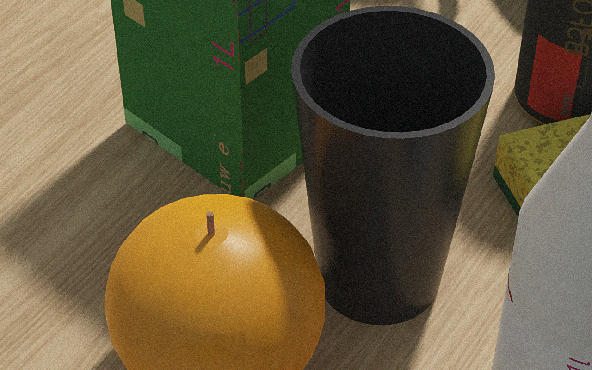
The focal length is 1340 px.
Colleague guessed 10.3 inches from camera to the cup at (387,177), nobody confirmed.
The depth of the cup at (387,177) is 18.3 inches.
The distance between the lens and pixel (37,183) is 23.3 inches.
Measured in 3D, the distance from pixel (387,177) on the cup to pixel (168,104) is 5.9 inches.
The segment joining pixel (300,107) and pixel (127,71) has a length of 5.8 inches.
